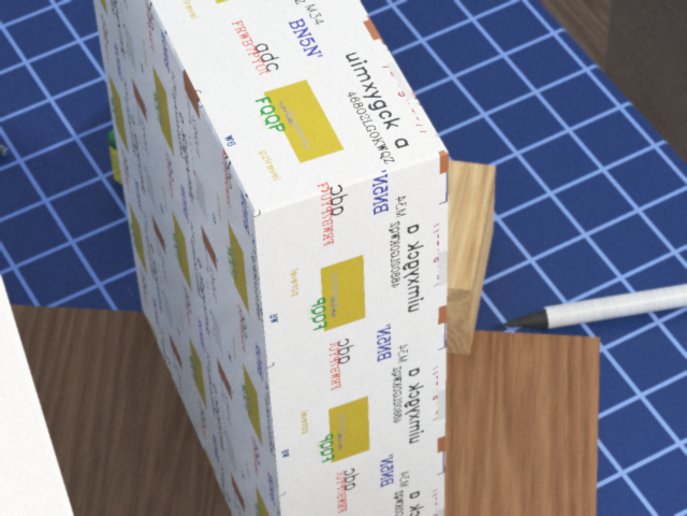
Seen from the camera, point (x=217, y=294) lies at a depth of 69 cm.
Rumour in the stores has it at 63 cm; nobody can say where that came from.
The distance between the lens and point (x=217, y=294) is 69 cm.
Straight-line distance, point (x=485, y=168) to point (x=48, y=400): 19 cm.
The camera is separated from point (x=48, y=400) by 85 cm.
